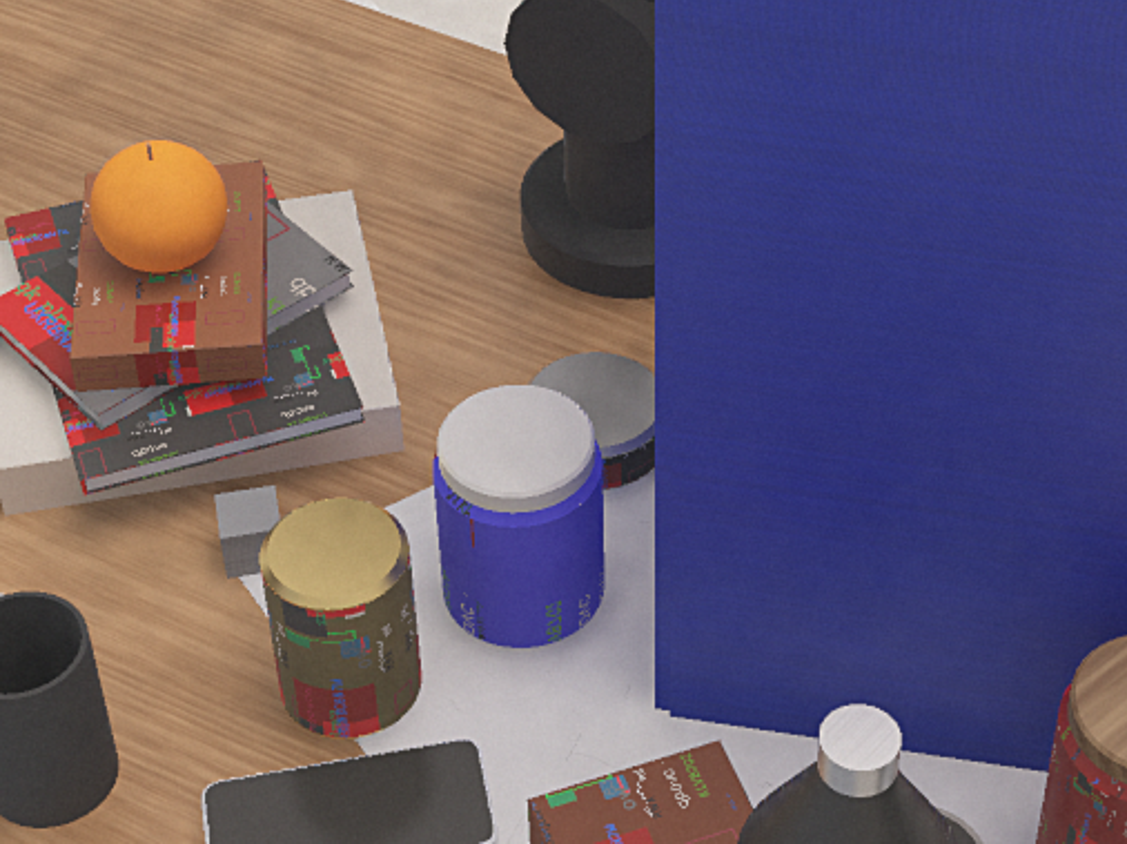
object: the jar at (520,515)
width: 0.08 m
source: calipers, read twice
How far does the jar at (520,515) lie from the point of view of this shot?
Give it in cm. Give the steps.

Physical span = 8.0 cm, as given
Edge pixels: (438, 518), (603, 515)
Span in the image = √((603 − 438)² + (518 − 515)²) = 165 px
Focal length ≈ 2520 px
Distance from the camera = focal length × physical span / span in the image = 2520 × 8.0 / 165 = 122.2 cm
